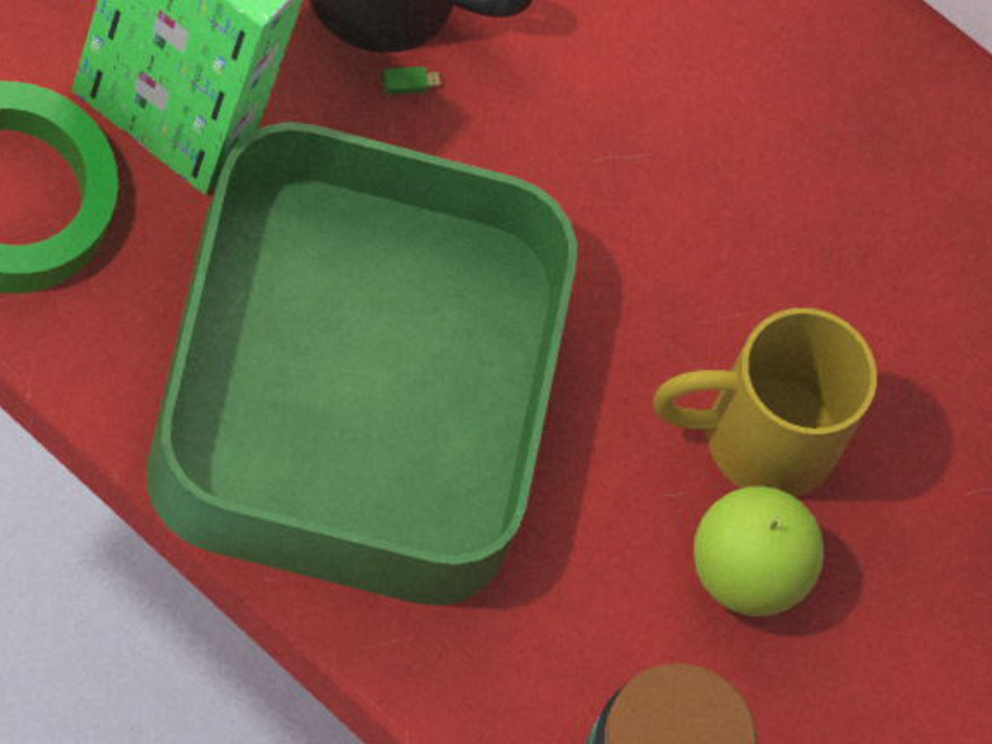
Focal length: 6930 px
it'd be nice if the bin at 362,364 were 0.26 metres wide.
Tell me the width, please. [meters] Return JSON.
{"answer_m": 0.19}

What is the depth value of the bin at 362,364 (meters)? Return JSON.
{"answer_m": 3.48}

